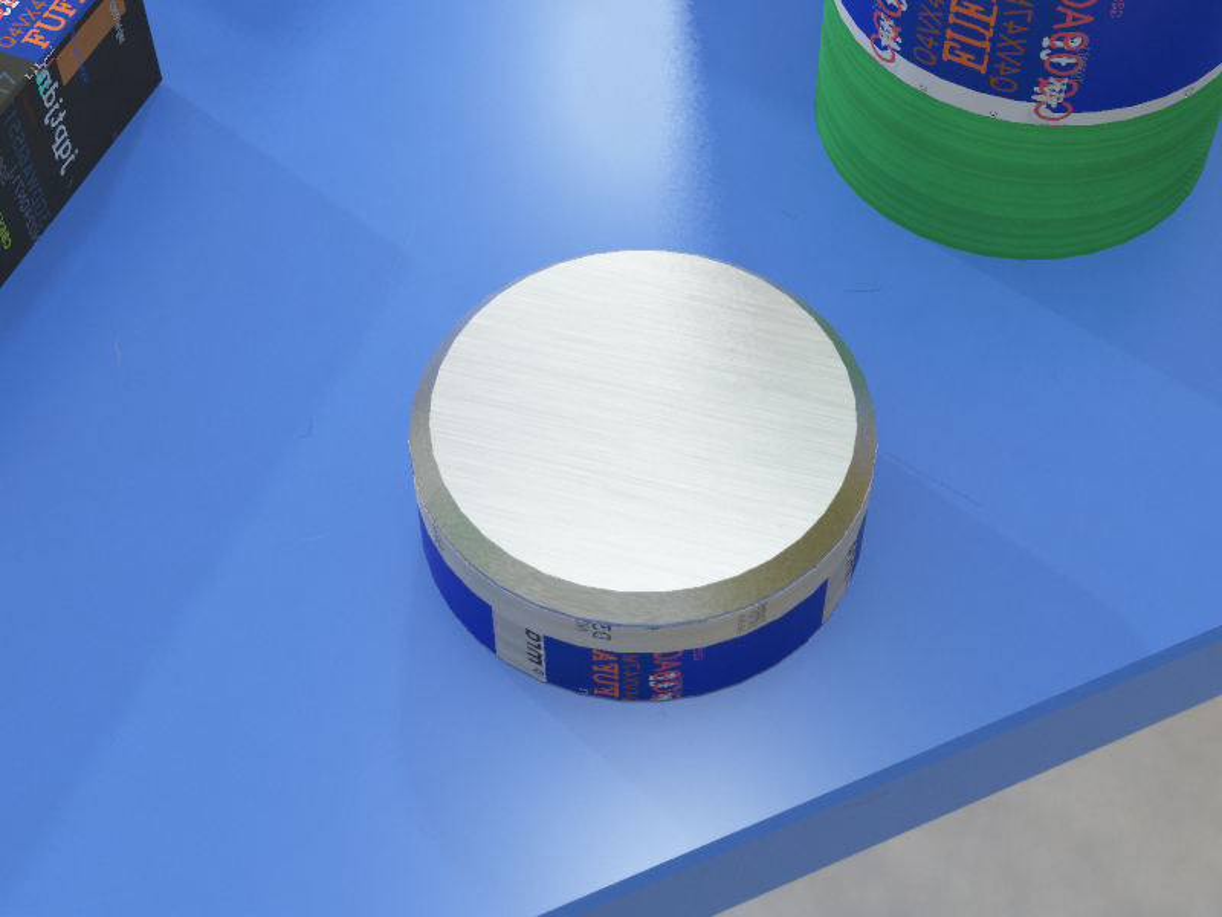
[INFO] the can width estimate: 8 centimeters.
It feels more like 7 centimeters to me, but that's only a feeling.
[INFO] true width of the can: 8 centimeters.
